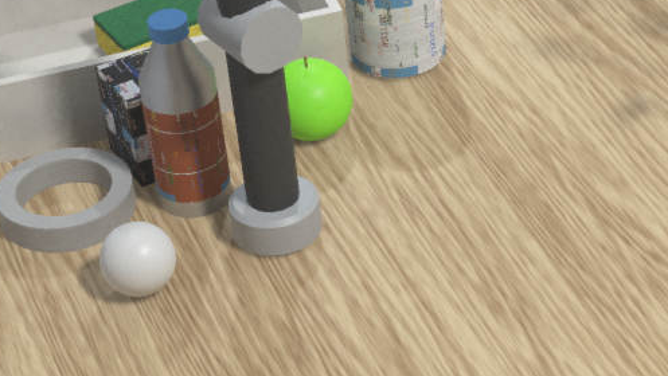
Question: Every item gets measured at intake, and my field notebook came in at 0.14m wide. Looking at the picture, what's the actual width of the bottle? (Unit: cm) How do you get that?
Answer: Depth ~ 169.2 cm
Edges: (145, 119), (219, 107)
Apparent size = sqrt((219 - 145)**2 + (119 - 107)**2) = 75 px
Focal length ~ 2190 px
Real size = depth * apparent size / focal length = 169.2 * 75 / 2190 = 5.8 cm
